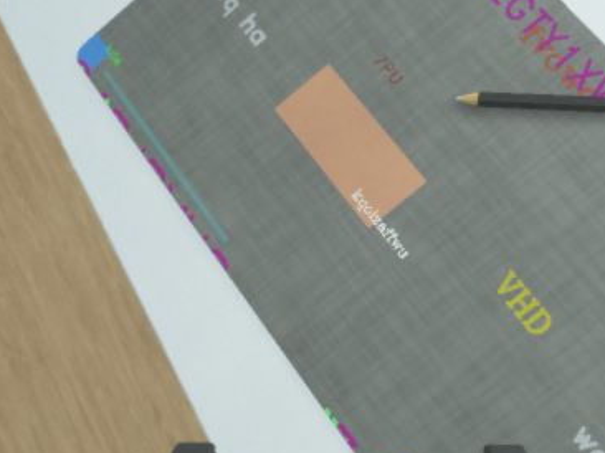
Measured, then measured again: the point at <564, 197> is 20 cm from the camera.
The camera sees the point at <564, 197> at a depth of 20 cm.
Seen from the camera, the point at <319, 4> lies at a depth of 23 cm.
